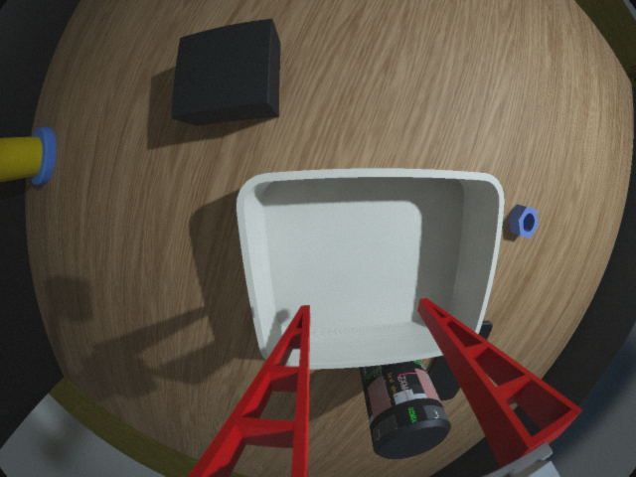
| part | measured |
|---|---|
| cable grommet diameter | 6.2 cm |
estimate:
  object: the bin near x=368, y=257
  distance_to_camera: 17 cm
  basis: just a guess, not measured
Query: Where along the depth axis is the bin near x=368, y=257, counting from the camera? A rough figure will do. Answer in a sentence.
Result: The camera is 22 cm from the bin near x=368, y=257.
